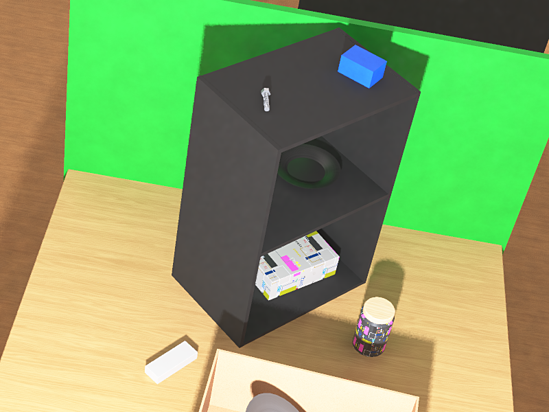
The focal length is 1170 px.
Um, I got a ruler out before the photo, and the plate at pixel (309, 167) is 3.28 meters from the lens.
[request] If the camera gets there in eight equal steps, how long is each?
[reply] 0.41 meters
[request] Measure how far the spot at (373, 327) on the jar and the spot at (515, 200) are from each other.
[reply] 0.7 meters
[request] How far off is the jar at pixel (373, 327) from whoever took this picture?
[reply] 3.2 meters
